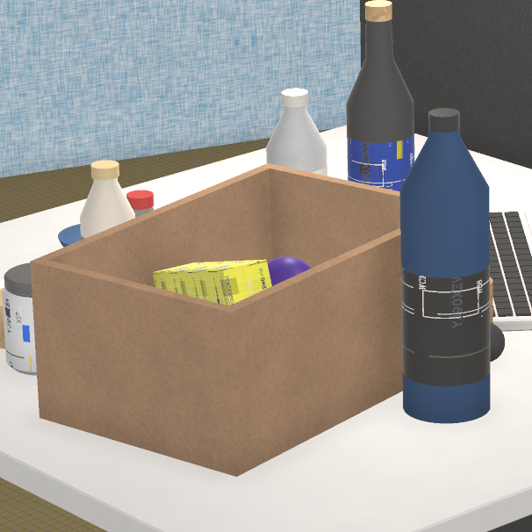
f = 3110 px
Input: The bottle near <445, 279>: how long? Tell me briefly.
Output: The longest visible dimension of the bottle near <445, 279> is 1 foot.
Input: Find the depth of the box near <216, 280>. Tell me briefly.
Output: The depth of the box near <216, 280> is 10.1 feet.
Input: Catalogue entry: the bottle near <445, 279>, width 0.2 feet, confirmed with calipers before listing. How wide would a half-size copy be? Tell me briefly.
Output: Going by the figure you gave, it's 0.1 feet.
